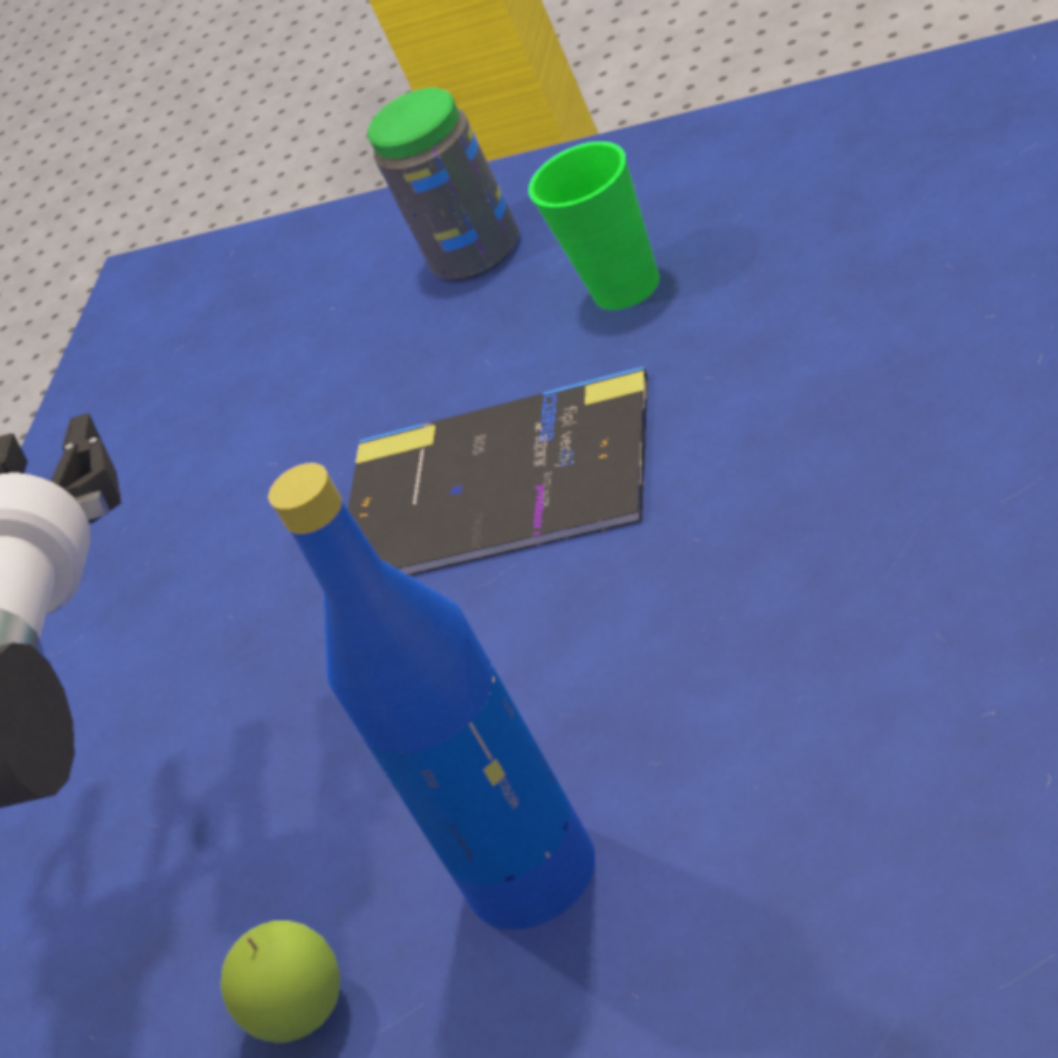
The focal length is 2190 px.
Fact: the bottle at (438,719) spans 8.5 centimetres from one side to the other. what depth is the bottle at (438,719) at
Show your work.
Physical size ≈ 8.5 cm (as stated)
Endpoints: (359, 731), (486, 655)
Size in pixels = sqrt((486 - 359)^2 + (731 - 655)^2) = 148 px
Depth = focal length * physical size / size in pixels = 2190 * 8.5 / 148 = 125.8 cm
